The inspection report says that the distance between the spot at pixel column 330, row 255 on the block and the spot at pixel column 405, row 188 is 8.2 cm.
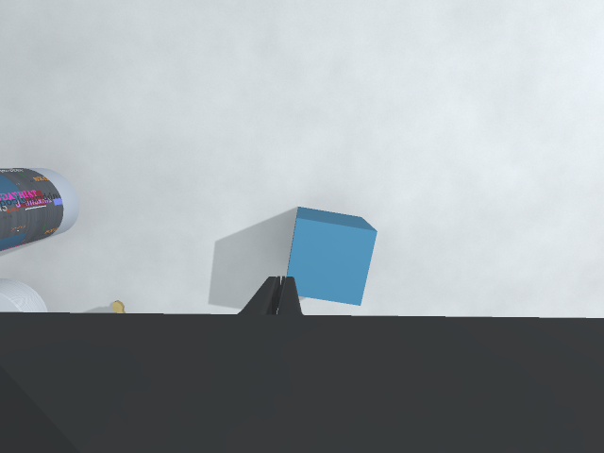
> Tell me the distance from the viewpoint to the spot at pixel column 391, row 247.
22.4 cm.
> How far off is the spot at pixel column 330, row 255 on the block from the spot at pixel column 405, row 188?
8.2 cm
